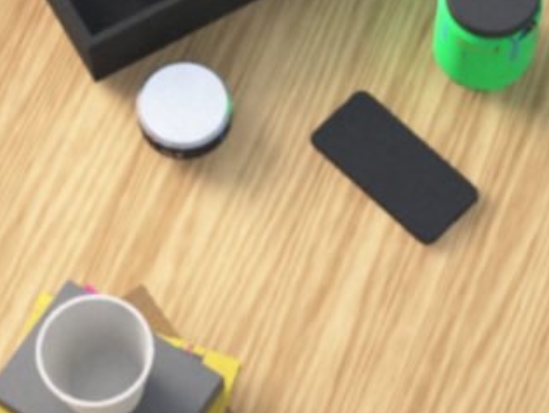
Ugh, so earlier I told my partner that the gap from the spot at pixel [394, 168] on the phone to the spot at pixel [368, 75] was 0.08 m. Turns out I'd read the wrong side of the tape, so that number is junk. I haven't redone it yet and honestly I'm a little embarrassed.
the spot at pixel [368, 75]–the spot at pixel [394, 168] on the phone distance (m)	0.1
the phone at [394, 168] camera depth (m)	2
